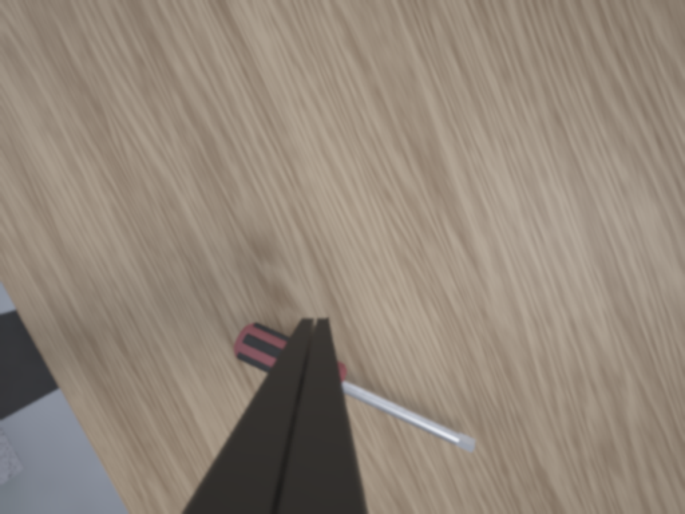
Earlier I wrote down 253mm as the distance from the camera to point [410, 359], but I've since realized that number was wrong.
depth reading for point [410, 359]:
200mm.
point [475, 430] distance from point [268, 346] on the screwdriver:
136mm.
